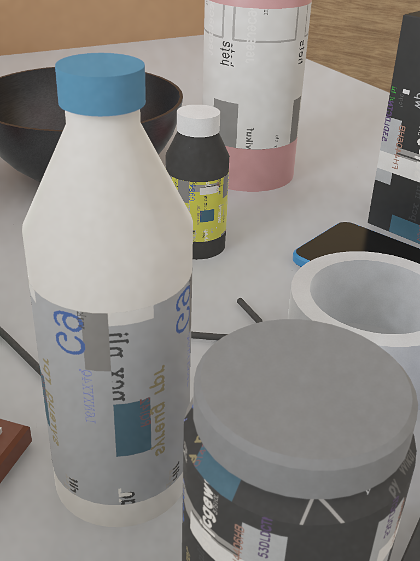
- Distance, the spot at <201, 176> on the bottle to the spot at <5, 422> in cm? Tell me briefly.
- About 21.8 centimetres apart.
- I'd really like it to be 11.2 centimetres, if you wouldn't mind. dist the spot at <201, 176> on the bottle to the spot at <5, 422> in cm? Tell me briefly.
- 21.8 centimetres
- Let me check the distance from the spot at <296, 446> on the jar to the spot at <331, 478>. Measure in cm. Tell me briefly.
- roughly 1.2 centimetres
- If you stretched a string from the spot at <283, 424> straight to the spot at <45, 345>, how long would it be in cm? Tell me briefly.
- Somewhere around 11.7 centimetres.
